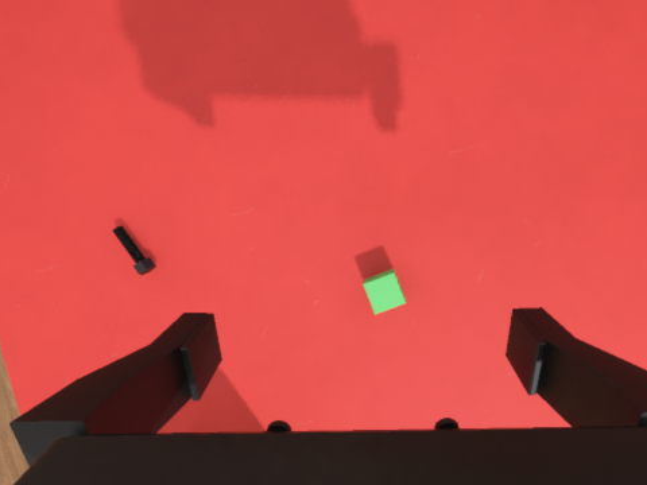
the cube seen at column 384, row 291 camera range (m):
0.244
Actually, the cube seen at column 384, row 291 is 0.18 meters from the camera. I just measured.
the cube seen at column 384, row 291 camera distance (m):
0.18
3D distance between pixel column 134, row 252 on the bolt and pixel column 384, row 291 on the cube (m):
0.143
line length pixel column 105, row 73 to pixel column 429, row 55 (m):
0.184
